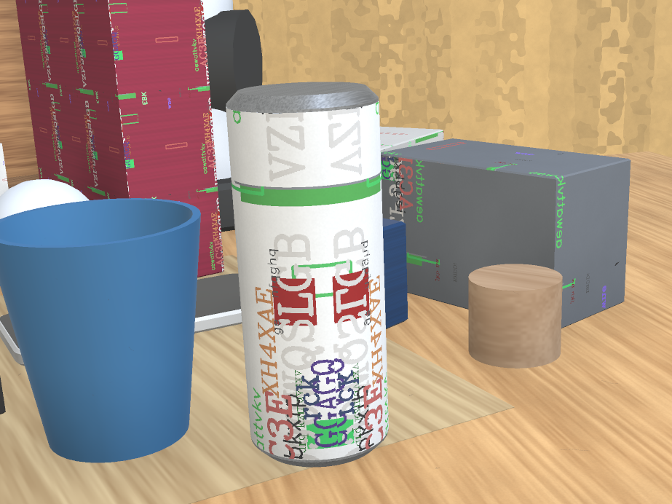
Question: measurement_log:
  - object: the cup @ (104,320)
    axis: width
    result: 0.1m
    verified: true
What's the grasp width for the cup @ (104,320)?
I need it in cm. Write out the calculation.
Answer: True size ≈ 10.0 cm, as given
No estimate is needed, so the answer is 10.0 cm.
